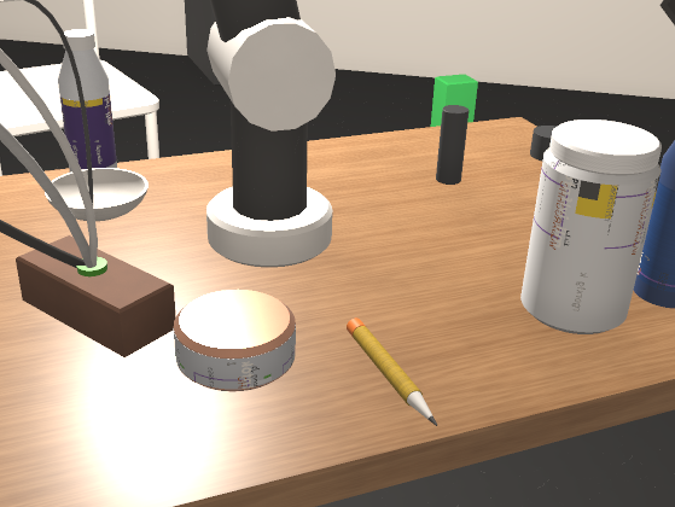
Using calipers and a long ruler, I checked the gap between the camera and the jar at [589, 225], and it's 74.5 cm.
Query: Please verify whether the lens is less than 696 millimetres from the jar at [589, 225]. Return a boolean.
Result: False
